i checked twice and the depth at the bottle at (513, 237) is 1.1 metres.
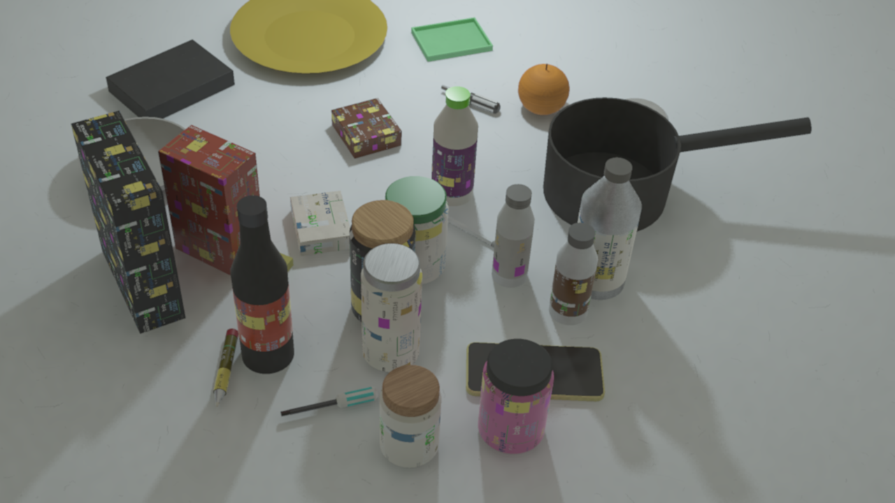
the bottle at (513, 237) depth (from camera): 1.1 metres.
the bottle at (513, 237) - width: 0.04 metres.
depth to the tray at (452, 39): 1.46 metres.
